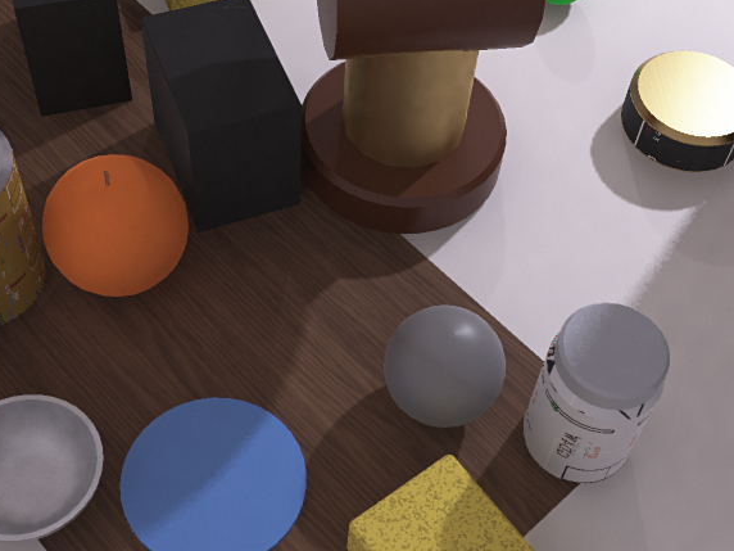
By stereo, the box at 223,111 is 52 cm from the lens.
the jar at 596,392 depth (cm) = 44.6
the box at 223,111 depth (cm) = 52
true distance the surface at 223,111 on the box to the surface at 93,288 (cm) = 9.9
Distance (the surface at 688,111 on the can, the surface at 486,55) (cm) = 11.9
